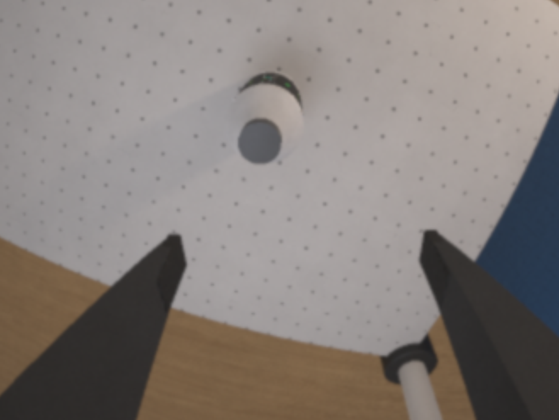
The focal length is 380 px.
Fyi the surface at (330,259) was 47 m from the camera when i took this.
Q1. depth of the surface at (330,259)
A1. I think there's been a mix-up: it looks like 47.4 centimetres, not 47 m.

